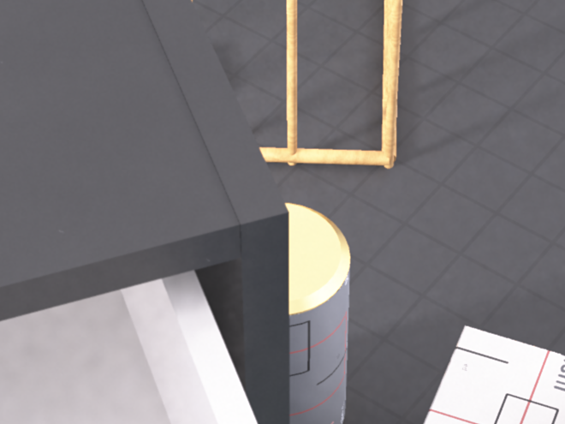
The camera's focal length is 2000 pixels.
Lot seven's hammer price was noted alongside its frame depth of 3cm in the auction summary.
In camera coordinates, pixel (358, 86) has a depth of 113.3cm.
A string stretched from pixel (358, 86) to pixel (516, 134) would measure 9.5cm.
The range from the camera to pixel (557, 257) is 104.8cm.
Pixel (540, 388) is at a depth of 89.7cm.
